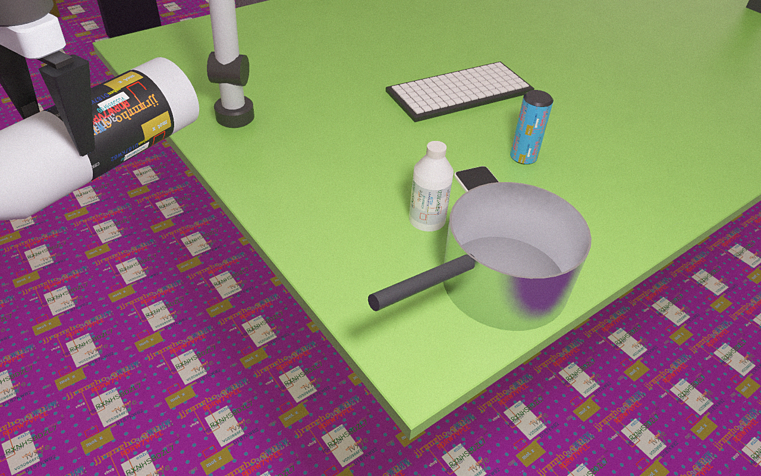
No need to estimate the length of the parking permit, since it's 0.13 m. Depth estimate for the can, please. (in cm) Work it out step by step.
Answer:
Actual size ≈ 13.8 cm
Edge pixels: (520, 163), (540, 90)
Size in pixels = sqrt((540 - 520)^2 + (163 - 90)^2) = 76 px
Focal length ≈ 620 px
Depth = focal length * actual size / size in pixels = 620 * 13.8 / 76 = 112.6 cm
